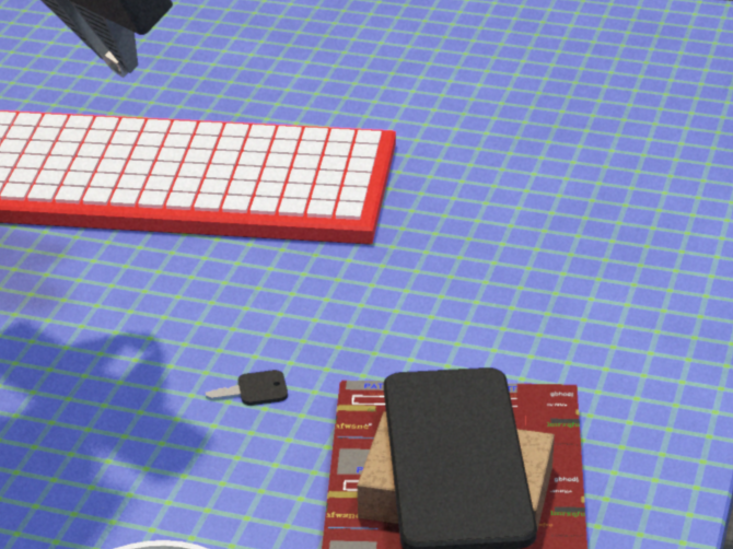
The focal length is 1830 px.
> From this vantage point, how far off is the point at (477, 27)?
1460 millimetres
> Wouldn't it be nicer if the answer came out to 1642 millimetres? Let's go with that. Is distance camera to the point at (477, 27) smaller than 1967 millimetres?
yep
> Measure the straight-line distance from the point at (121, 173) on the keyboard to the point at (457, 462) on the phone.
414 millimetres
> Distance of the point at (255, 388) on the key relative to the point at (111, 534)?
140 millimetres
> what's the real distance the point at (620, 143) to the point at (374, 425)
379 millimetres
